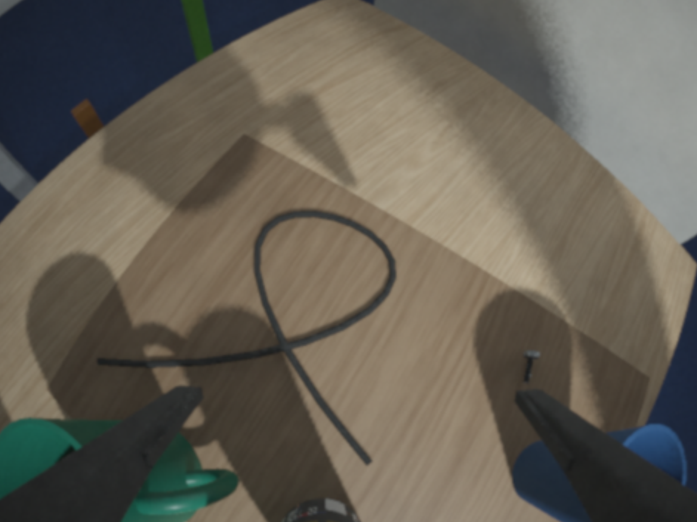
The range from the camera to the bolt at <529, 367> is 9.4 inches.
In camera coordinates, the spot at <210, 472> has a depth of 7 inches.
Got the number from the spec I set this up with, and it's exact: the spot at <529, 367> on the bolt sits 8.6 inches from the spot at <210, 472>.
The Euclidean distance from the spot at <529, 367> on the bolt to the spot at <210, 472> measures 8.6 inches.
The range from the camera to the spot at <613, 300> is 10.6 inches.
